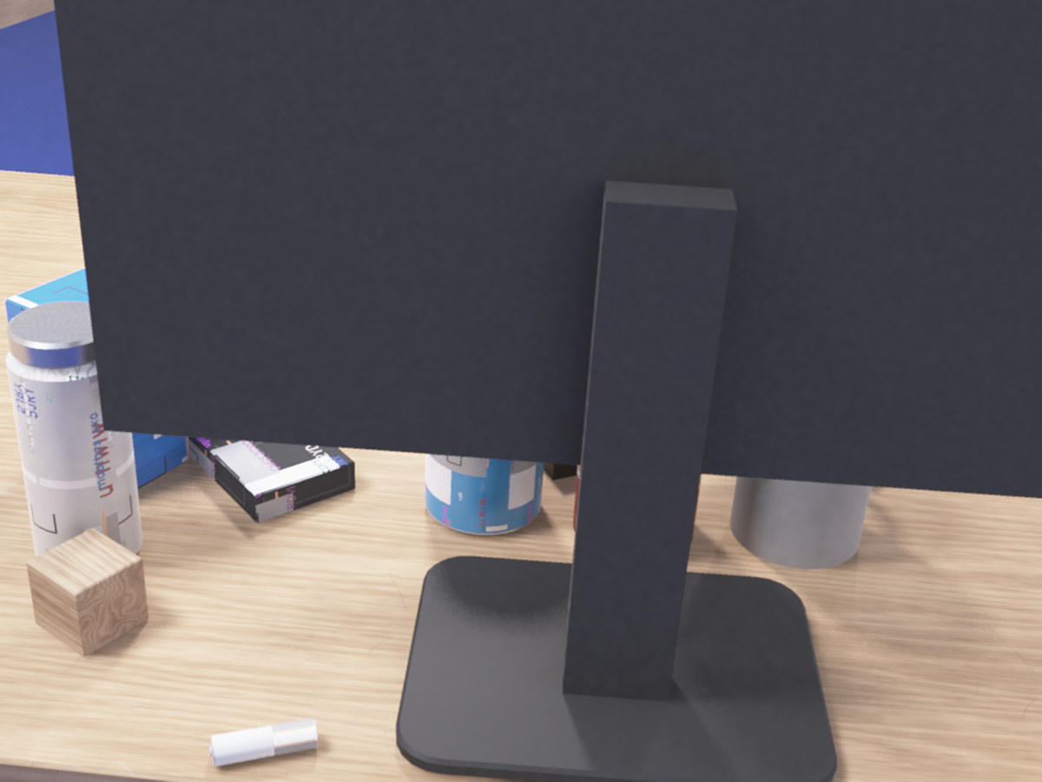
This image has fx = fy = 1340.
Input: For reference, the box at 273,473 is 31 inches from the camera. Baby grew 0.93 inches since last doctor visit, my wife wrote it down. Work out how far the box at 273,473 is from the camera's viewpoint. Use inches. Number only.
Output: 31
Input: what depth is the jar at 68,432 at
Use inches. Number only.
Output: 26.6
